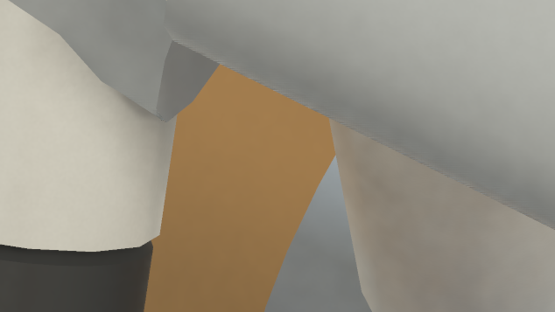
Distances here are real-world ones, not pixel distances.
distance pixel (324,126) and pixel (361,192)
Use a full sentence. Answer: The distance from pixel (324,126) to pixel (361,192) is 370 mm.
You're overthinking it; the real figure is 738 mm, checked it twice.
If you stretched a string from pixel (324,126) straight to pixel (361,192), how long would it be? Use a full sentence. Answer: The direct distance between pixel (324,126) and pixel (361,192) works out to 738 mm.
